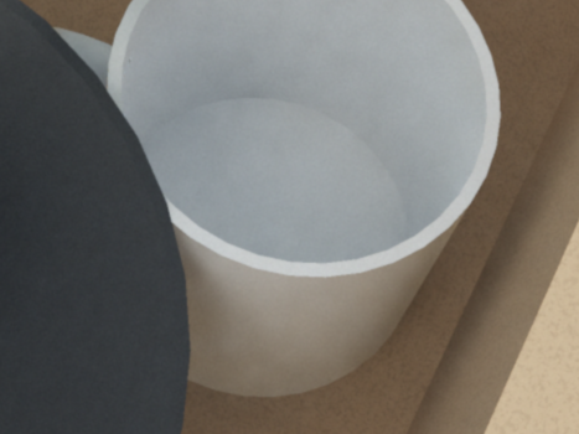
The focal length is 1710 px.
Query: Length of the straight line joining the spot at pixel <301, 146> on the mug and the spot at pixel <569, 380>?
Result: 200 mm
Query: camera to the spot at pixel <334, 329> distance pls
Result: 398 mm
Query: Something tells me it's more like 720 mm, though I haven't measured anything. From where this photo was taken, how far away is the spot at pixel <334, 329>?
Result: 398 mm
